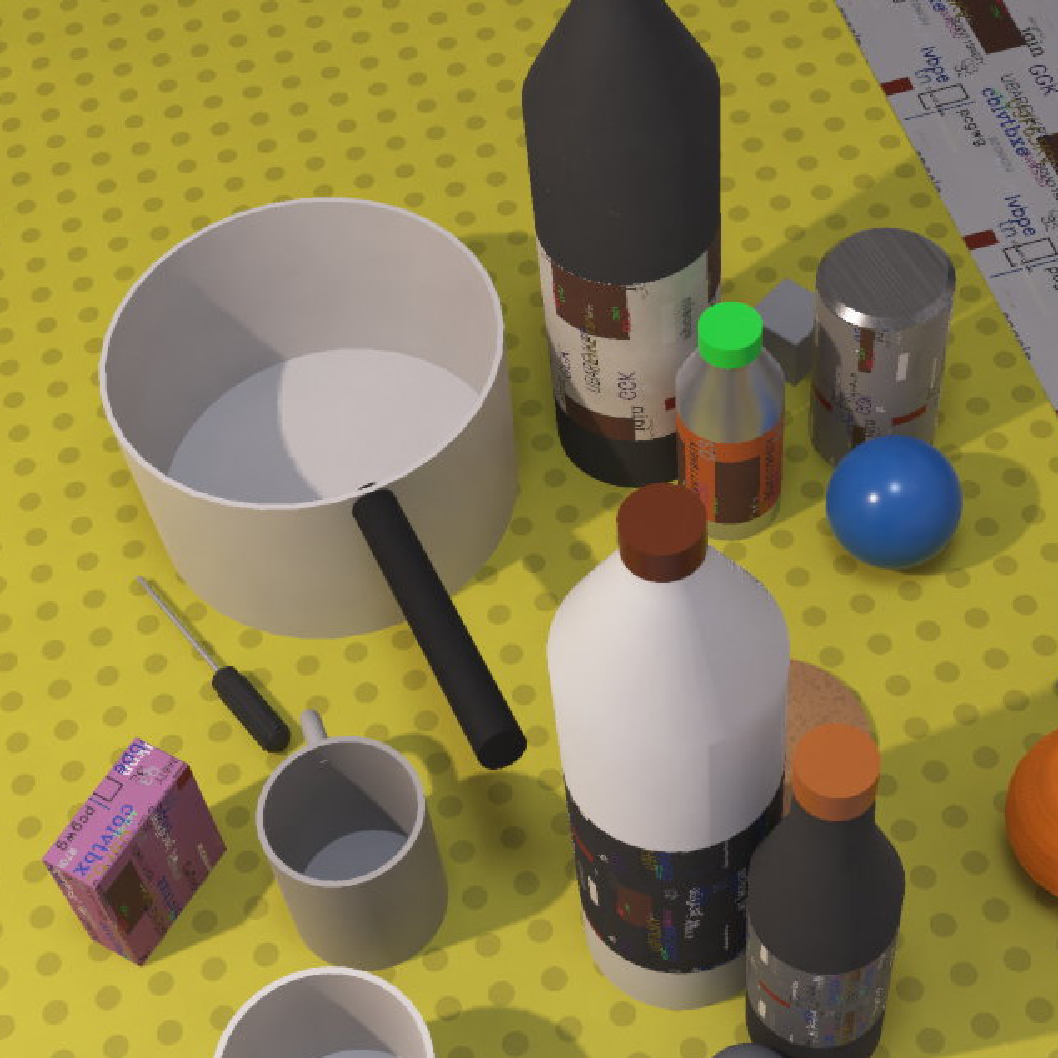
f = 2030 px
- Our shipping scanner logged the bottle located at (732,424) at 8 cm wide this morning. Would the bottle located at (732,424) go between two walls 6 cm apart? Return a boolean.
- false
